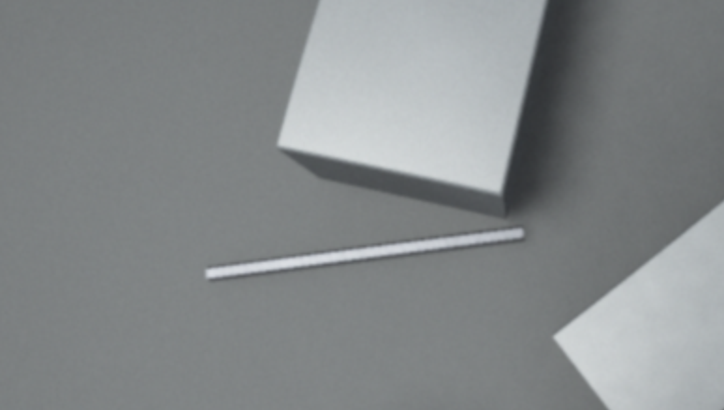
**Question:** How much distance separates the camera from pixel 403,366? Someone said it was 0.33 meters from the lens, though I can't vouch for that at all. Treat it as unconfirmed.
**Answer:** 0.18 meters

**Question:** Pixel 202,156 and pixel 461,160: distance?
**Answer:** 0.08 meters

